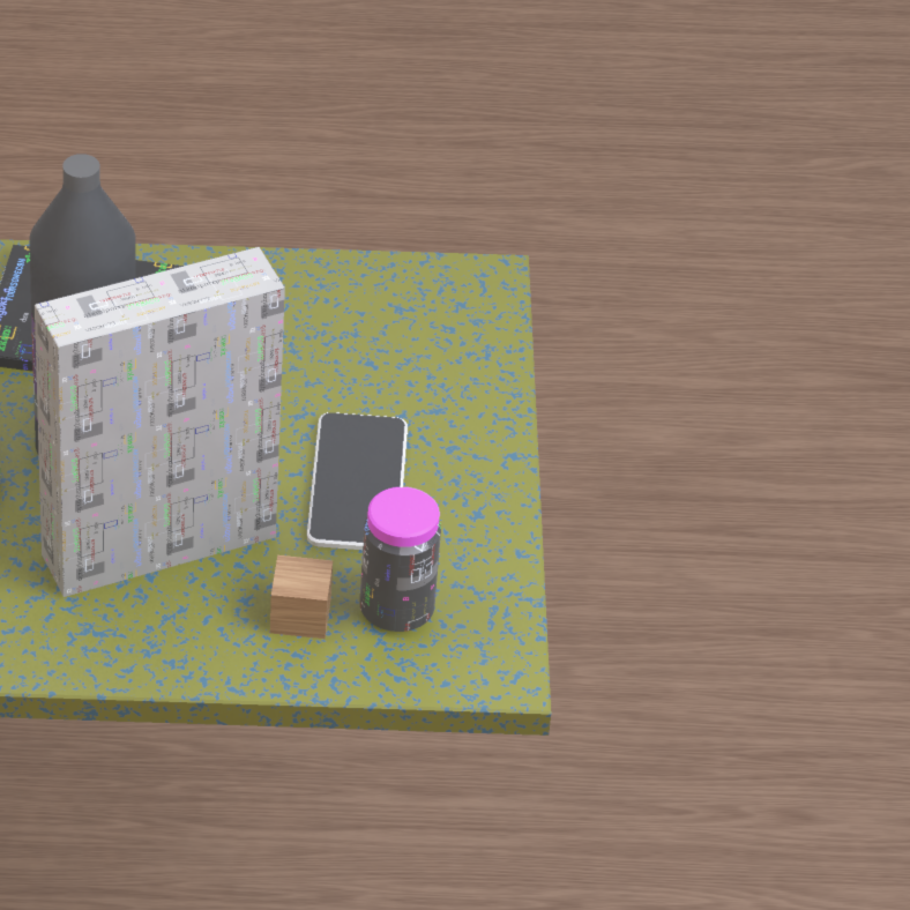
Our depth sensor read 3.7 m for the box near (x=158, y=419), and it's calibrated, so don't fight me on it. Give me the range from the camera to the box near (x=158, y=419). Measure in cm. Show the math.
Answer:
Distance = 370.0 cm (your figure)
So the depth is 370.0 cm.
